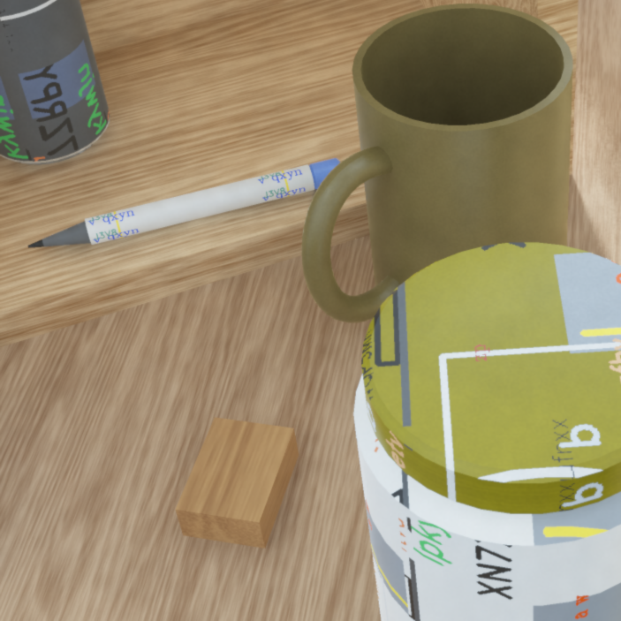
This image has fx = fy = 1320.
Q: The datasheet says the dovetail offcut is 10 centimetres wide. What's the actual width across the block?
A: 3.2 centimetres, roughly.
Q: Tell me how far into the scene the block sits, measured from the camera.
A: The block sits about 44.2 centimetres away.
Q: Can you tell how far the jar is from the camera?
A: Approximately 28.8 centimetres.
